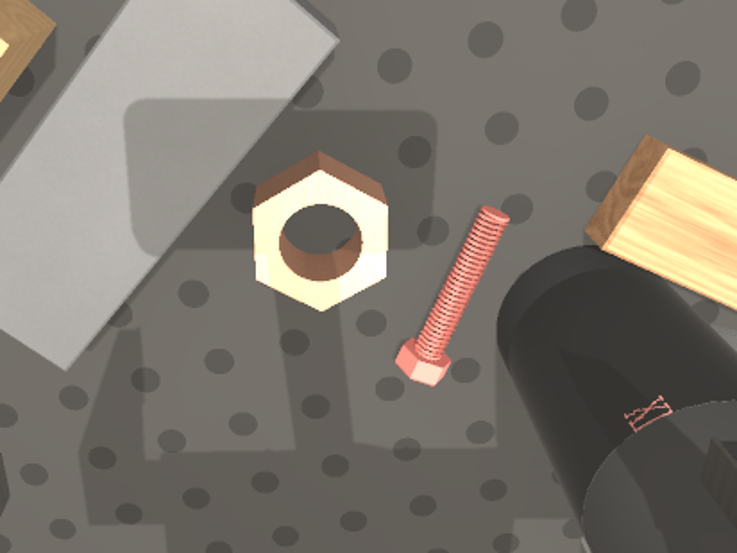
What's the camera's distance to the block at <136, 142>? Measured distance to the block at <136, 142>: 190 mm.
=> 190 mm
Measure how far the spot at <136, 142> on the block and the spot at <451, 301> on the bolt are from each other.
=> about 104 mm
